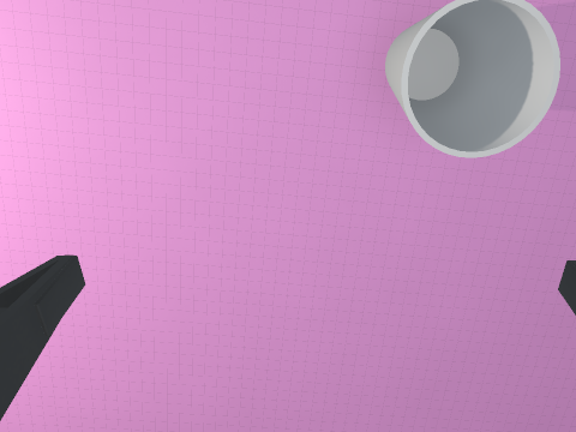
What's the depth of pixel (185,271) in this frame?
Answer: 379 mm
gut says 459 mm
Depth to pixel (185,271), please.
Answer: 379 mm
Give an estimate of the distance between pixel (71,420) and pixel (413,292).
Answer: 318 mm
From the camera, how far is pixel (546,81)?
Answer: 222 mm
